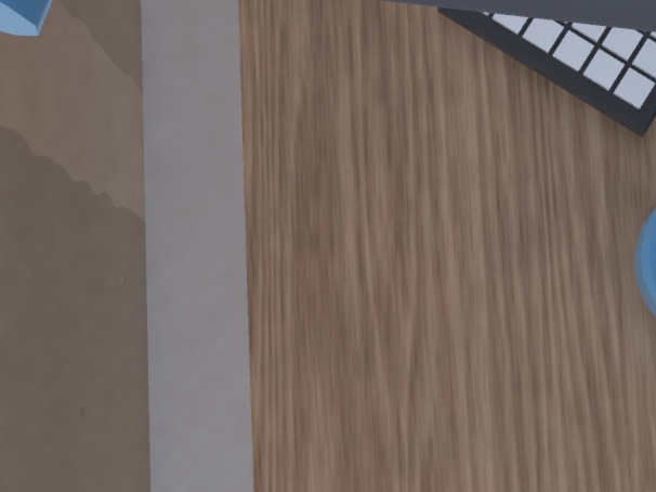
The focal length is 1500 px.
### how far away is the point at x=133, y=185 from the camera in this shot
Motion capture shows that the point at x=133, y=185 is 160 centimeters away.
160 centimeters

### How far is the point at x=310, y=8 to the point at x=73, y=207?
Approximately 56 centimeters

